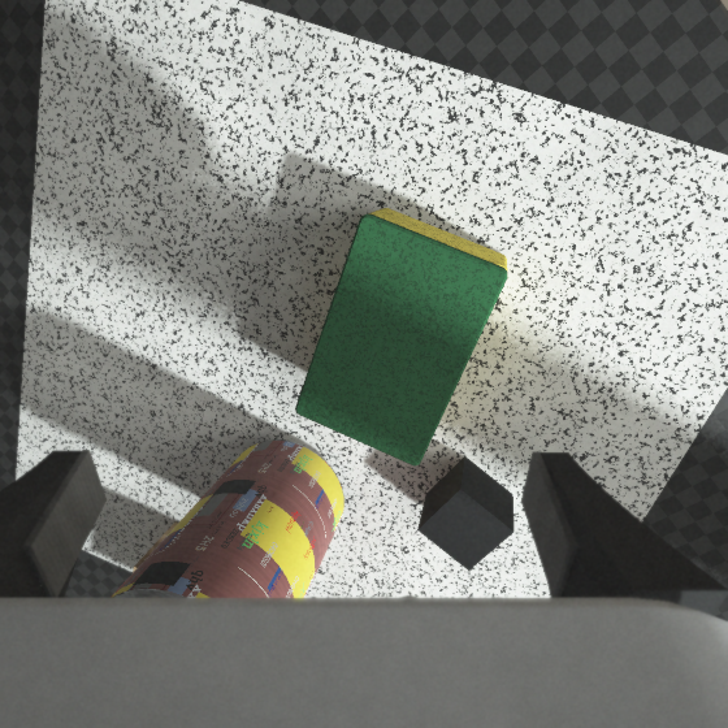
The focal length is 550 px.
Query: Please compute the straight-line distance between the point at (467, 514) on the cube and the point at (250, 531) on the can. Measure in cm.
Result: roughly 9.6 cm
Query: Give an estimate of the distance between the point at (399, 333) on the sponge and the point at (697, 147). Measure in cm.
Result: roughly 13.3 cm
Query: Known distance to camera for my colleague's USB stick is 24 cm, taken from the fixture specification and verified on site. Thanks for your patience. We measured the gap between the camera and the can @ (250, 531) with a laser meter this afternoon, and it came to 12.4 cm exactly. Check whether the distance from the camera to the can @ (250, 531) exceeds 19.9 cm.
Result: no
